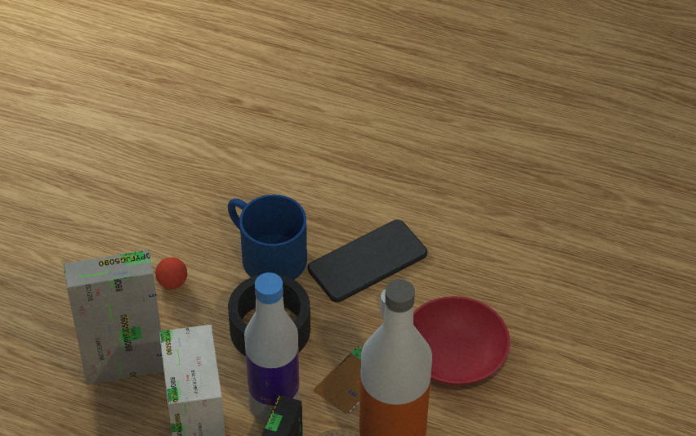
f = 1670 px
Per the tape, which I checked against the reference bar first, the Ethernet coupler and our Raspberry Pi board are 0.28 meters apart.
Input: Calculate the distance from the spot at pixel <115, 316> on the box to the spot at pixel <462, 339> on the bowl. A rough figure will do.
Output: 0.4 meters
